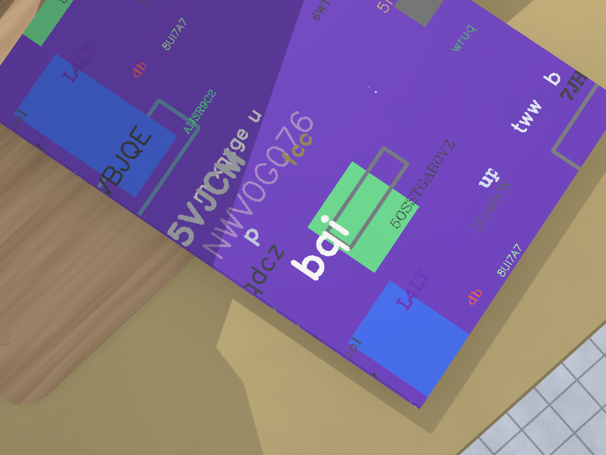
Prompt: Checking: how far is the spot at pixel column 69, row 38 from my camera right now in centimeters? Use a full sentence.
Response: The camera depth at the spot at pixel column 69, row 38 is 33.3 cm.

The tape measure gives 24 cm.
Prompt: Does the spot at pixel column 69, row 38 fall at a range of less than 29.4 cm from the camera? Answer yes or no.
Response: yes

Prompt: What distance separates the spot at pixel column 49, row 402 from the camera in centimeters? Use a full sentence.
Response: Measured from the camera, the spot at pixel column 49, row 402 is 24.9 cm away.

